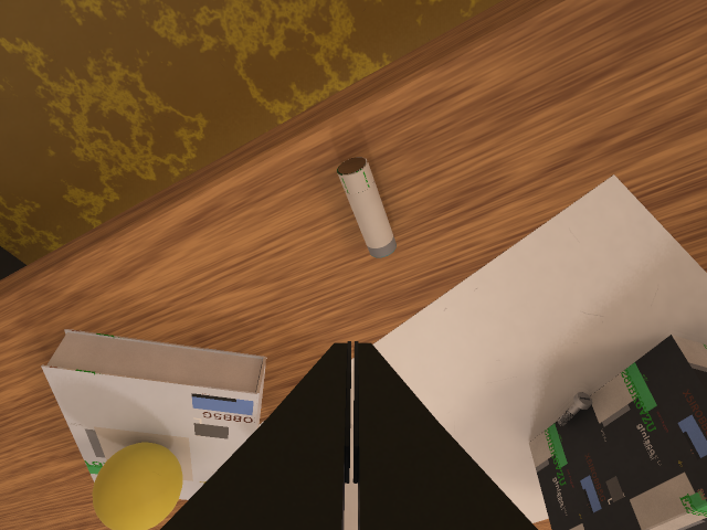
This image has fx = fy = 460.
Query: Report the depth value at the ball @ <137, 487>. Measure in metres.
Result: About 0.293 metres
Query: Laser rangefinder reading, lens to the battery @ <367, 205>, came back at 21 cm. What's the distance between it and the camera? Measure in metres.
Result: 0.21 metres
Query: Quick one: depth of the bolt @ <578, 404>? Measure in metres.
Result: About 0.326 metres
